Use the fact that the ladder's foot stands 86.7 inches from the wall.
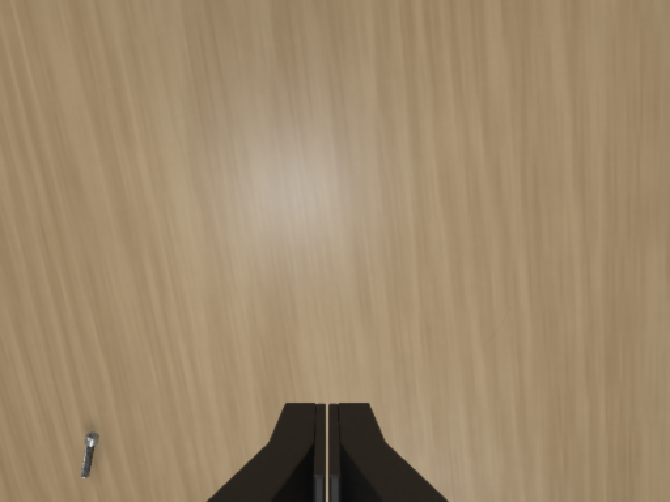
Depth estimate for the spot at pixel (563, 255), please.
6.9 inches
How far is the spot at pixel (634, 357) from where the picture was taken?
7.2 inches
